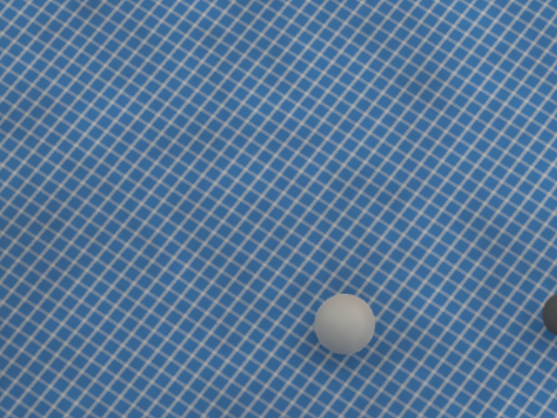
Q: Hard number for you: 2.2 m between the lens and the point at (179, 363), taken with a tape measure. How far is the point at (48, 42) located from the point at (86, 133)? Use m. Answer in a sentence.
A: The direct distance between the point at (48, 42) and the point at (86, 133) works out to 0.08 m.
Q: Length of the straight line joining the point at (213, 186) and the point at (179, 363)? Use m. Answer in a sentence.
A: Between the point at (213, 186) and the point at (179, 363), the distance is 0.13 m.
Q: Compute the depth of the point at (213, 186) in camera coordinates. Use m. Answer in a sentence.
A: The point at (213, 186) is at a depth of 2.26 m.
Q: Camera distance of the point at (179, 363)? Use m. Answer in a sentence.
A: The distance between the lens and the point at (179, 363) is 2.2 m.
